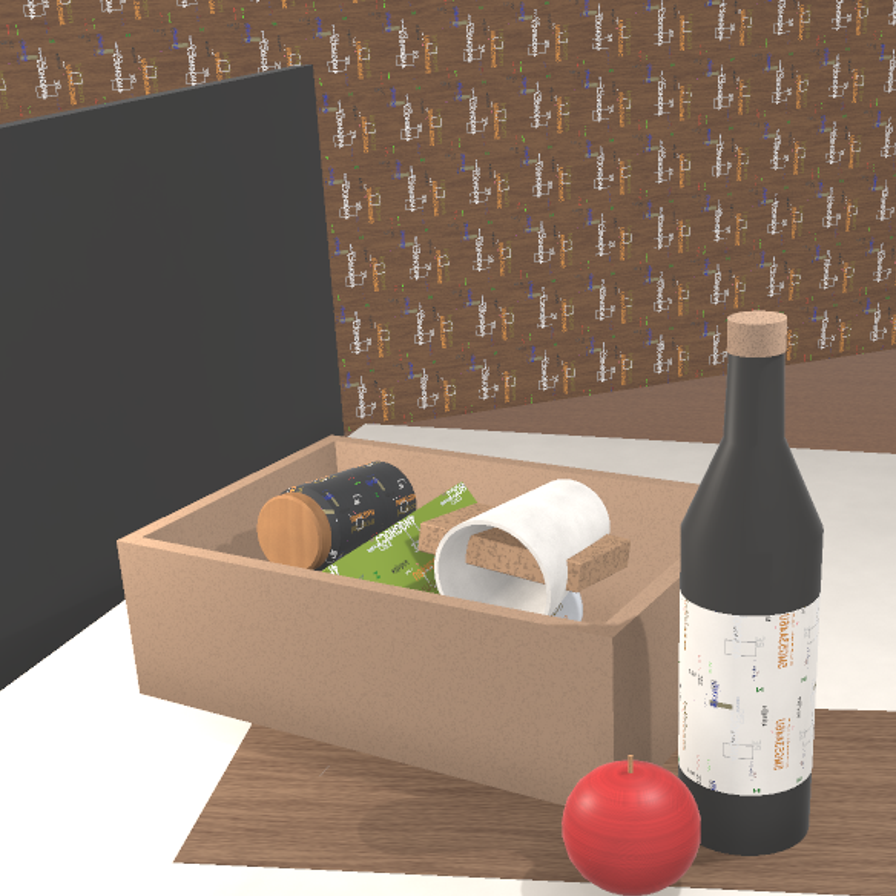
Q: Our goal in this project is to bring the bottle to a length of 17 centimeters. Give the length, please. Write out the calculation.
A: Depth: about 79.7 cm
Edge pixels: (748, 855), (753, 312)
Size in pixels = sqrt((753 - 748)^2 + (855 - 312)^2) = 543 px
Focal length: about 1480 px
Actual size = depth * size in pixels / focal length = 79.7 * 543 / 1480 = 29.2 cm
